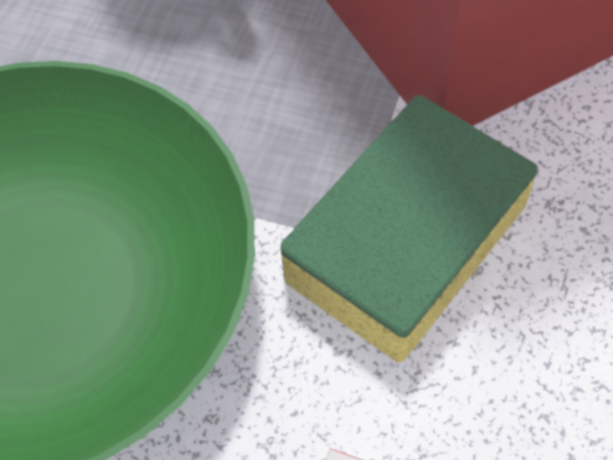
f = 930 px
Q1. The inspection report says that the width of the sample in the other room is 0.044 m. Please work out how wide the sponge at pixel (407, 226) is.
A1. 0.068 m.

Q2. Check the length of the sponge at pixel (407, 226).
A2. 0.103 m.

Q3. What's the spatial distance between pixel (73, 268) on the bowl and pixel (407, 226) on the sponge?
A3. 0.146 m.

